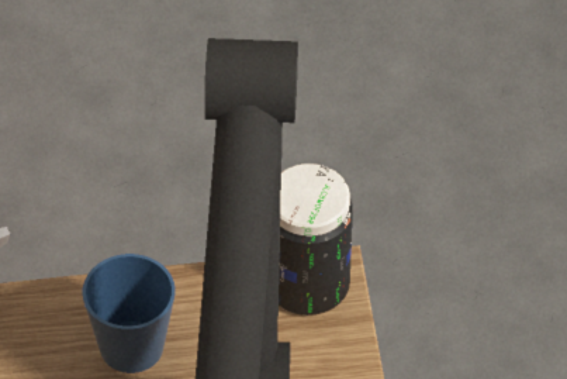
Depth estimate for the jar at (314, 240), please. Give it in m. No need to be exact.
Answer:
2.9 metres
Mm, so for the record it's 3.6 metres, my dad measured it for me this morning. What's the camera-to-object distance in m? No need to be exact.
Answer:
3.6 metres
